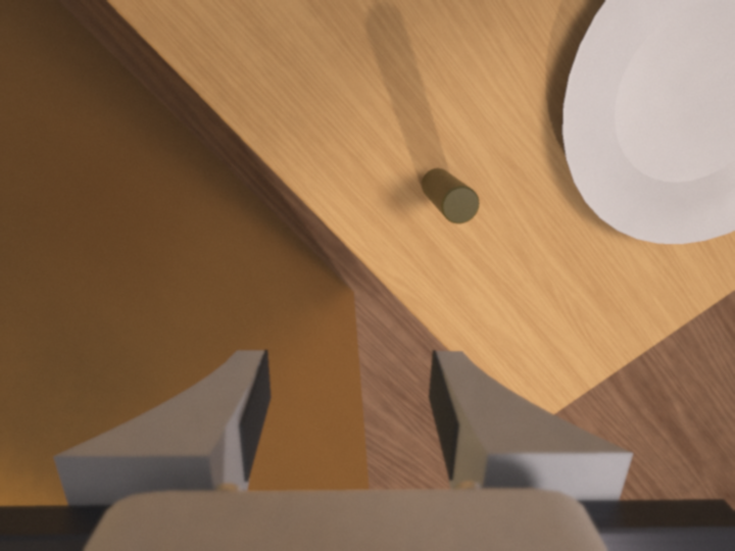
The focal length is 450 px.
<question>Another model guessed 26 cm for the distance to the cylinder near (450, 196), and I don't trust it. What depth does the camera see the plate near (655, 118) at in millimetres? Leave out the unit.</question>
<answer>355</answer>
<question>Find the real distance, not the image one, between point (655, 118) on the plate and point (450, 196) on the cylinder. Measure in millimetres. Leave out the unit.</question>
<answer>198</answer>
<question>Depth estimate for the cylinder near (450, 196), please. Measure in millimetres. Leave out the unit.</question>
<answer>292</answer>
